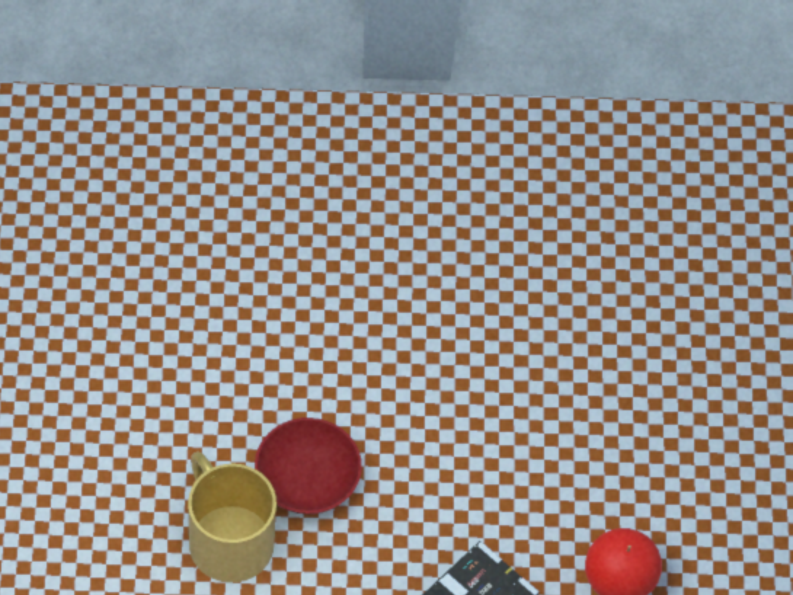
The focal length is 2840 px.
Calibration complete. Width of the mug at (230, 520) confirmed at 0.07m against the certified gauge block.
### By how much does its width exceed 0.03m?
0.04m

